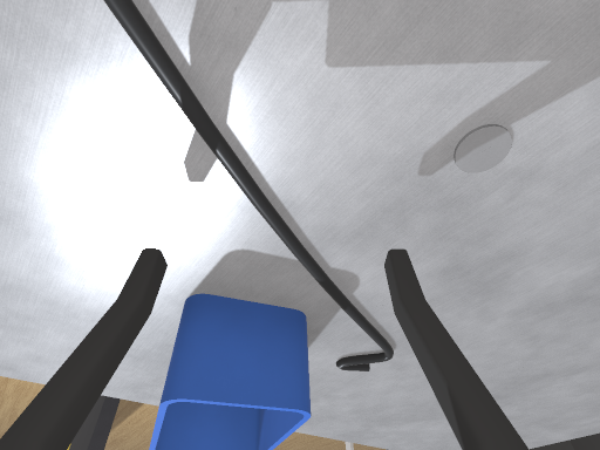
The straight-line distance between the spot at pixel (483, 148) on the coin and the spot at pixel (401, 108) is 40 mm.
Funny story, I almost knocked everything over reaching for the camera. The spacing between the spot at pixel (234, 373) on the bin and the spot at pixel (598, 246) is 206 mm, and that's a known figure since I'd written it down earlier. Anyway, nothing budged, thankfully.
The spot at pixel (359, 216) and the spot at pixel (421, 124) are 51 mm apart.
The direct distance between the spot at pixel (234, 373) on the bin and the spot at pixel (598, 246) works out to 206 mm.
